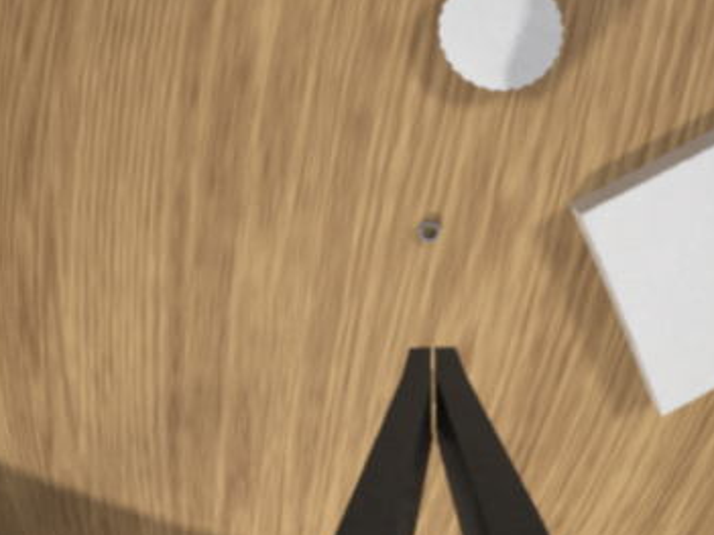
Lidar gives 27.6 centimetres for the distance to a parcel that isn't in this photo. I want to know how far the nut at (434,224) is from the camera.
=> The depth is 27.7 centimetres.
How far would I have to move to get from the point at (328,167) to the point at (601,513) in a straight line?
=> Close to 28 centimetres.
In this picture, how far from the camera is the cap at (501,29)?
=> Depth: 23.2 centimetres.
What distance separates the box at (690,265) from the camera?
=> 25.1 centimetres from the camera.
